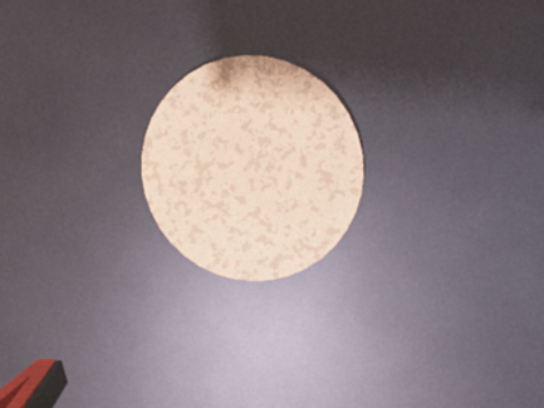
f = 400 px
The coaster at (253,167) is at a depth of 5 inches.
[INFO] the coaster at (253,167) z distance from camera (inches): 5
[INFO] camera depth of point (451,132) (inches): 5
